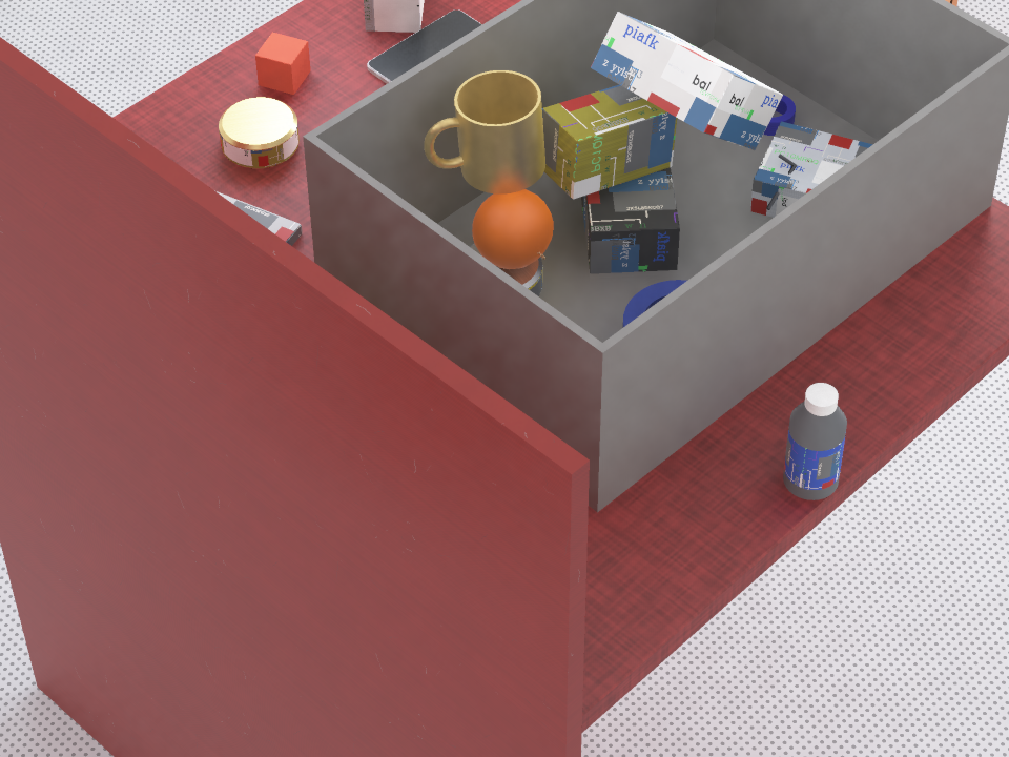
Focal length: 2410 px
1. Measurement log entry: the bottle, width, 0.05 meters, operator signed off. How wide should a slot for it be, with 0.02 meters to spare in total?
0.07 meters
